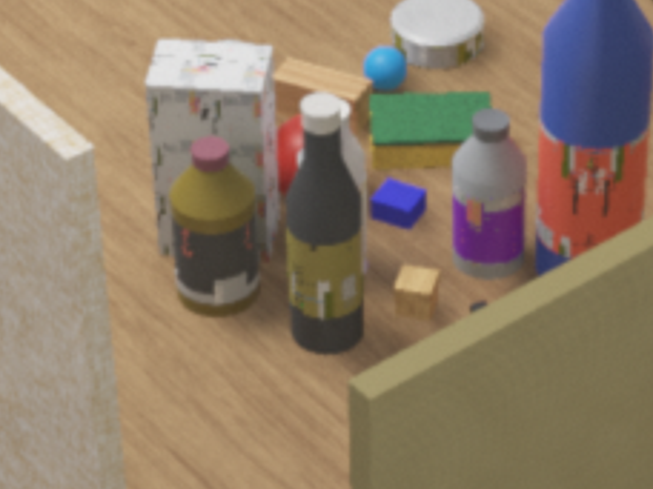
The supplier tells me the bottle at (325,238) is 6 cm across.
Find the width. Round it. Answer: 6 cm
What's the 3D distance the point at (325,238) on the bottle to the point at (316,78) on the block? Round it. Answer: About 34 cm
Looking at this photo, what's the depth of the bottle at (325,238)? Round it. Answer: About 220 cm
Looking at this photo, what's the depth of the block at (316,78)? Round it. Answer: About 250 cm
